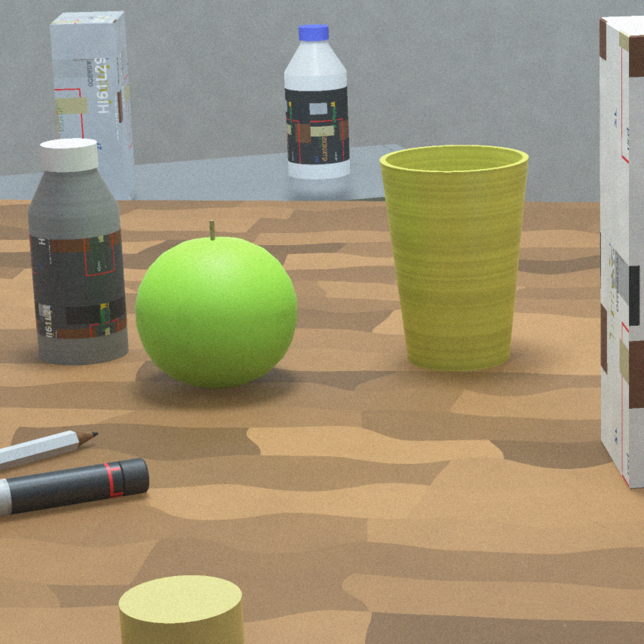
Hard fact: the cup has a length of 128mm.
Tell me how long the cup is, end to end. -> 128mm.
